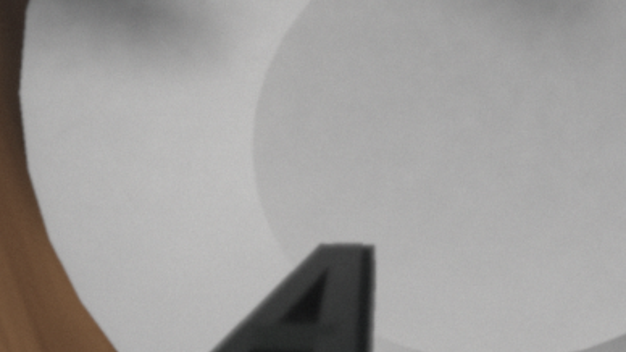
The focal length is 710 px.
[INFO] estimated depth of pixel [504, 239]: 4.6 inches.
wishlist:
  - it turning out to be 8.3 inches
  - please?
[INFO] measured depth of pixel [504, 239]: 4.6 inches.
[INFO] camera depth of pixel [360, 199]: 4.6 inches.
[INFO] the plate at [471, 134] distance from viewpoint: 4.3 inches.
